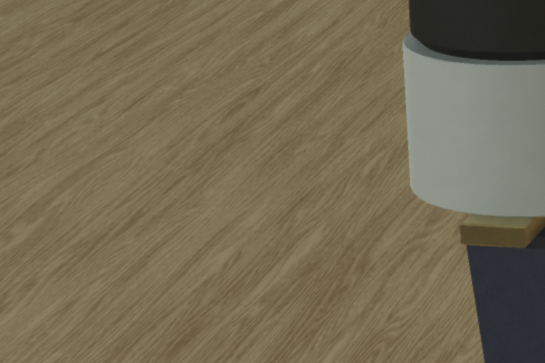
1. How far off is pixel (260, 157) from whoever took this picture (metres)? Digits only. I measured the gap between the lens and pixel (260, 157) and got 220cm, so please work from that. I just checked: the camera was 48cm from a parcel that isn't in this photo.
2.2
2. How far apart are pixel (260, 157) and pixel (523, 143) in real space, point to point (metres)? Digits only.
1.523
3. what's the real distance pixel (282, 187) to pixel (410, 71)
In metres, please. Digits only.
1.409
